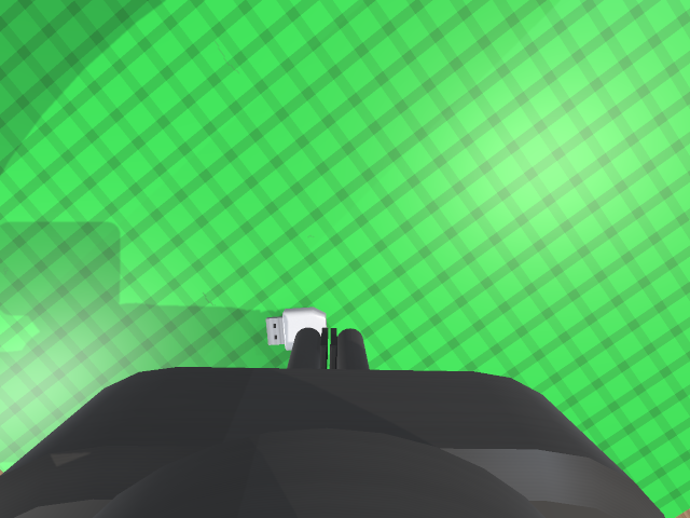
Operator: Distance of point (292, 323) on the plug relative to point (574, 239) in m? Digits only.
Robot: 0.15
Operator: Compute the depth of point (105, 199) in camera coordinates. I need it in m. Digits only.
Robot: 0.192
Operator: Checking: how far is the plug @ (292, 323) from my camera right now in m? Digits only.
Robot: 0.19
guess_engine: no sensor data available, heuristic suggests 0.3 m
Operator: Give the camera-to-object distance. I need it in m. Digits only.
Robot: 0.19
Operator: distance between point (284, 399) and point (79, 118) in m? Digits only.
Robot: 0.202
